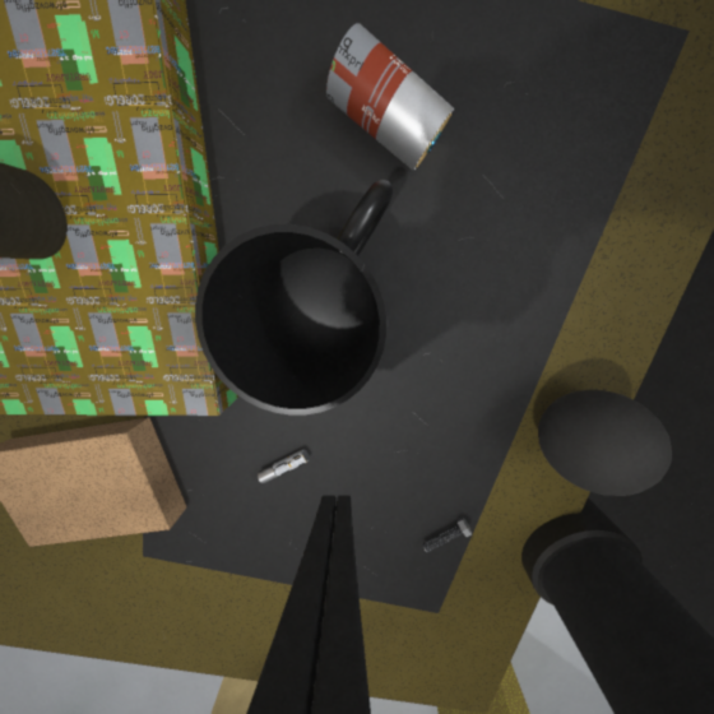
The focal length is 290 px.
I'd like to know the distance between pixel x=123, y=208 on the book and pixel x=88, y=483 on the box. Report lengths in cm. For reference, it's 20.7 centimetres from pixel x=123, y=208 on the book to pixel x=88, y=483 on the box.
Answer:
20.7 centimetres
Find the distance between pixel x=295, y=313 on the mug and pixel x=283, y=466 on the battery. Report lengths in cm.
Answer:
12.3 centimetres
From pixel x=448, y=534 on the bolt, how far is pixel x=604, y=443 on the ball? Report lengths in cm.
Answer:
14.8 centimetres
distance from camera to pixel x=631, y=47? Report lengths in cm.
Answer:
15.9 centimetres
